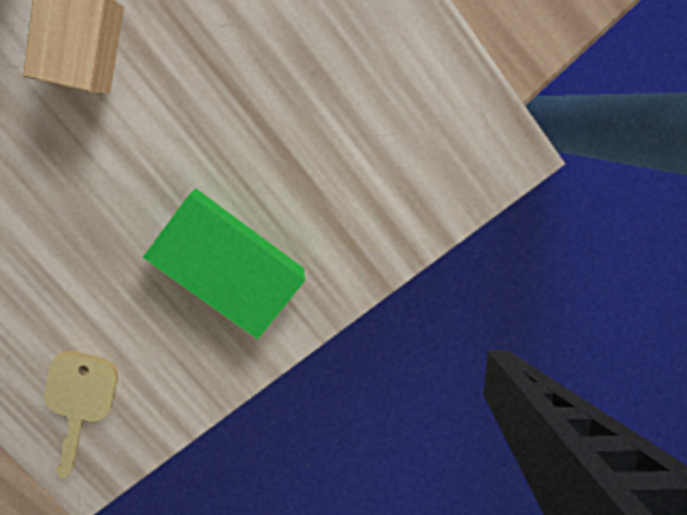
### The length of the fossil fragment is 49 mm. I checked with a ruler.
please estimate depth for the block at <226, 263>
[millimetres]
198 mm

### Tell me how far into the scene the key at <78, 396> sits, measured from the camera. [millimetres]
218 mm

